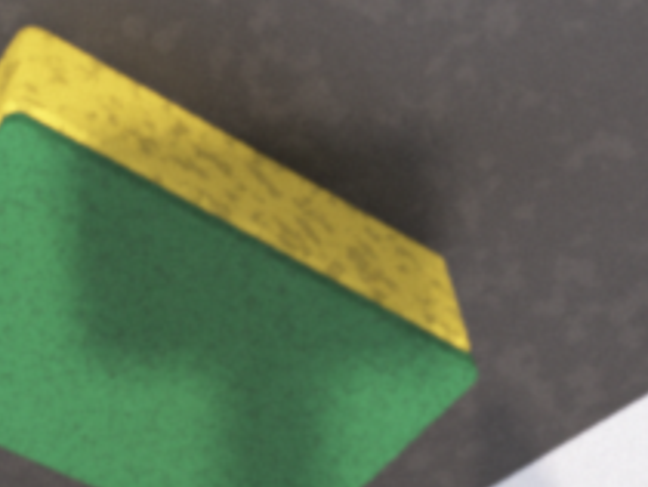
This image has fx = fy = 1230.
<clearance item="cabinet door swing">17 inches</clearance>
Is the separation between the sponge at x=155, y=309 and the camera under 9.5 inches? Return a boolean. True
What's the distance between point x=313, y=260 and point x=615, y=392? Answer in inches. 3.8 inches.
